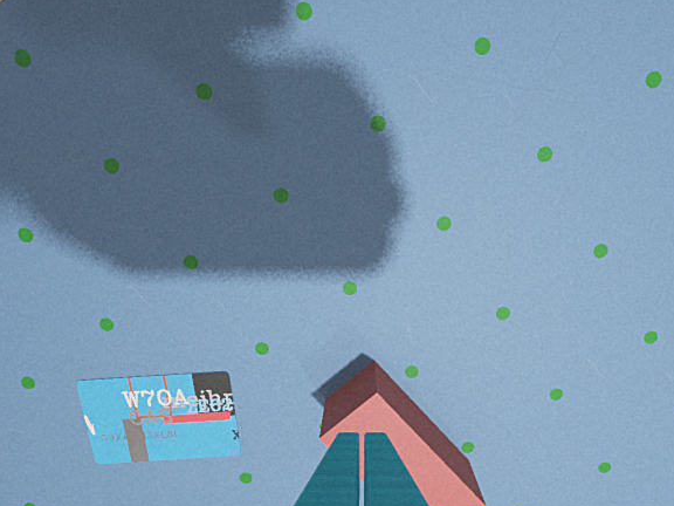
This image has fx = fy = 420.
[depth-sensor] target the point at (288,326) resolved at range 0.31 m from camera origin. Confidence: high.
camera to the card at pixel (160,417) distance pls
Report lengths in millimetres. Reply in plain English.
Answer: It's 329 mm away.
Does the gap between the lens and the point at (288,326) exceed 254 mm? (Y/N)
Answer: Y
